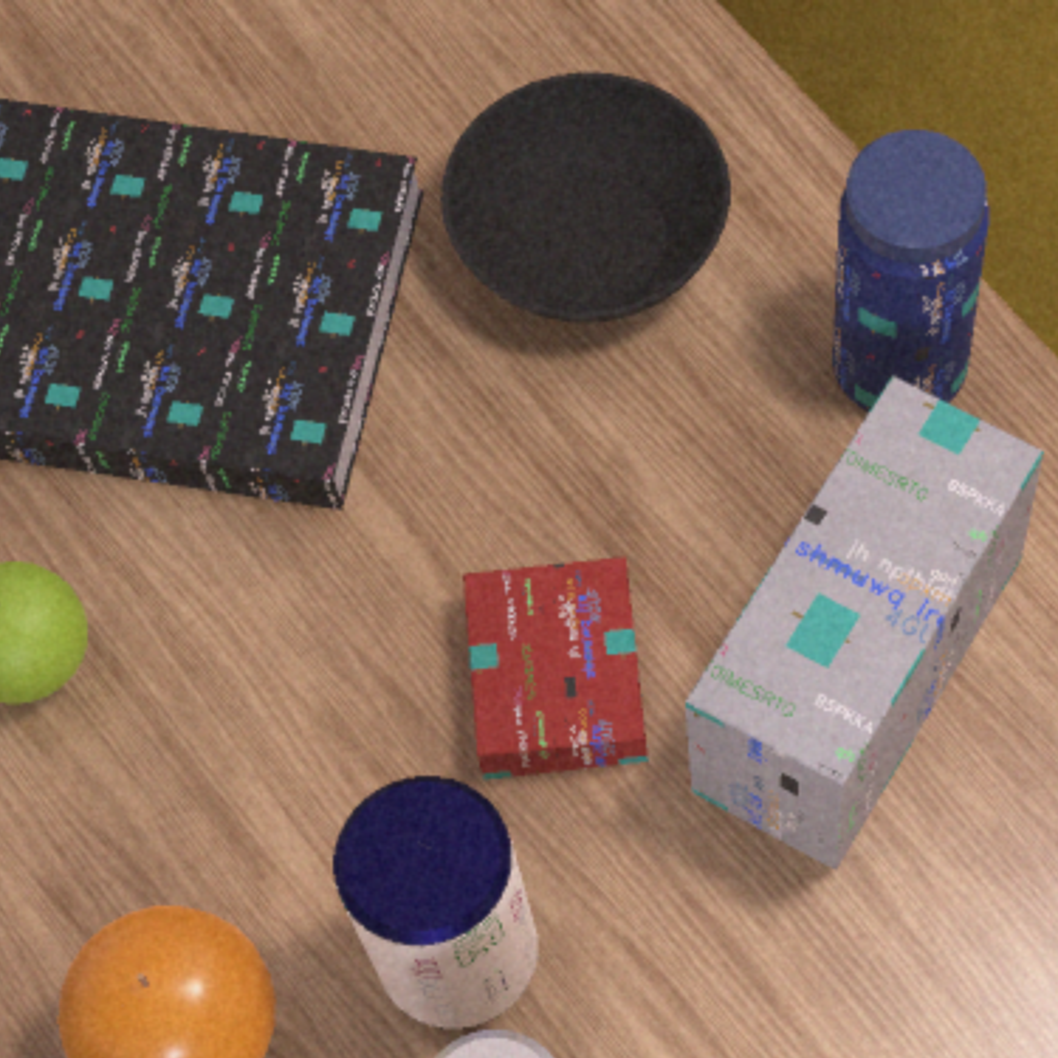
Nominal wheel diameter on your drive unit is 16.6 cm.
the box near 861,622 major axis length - 19 cm
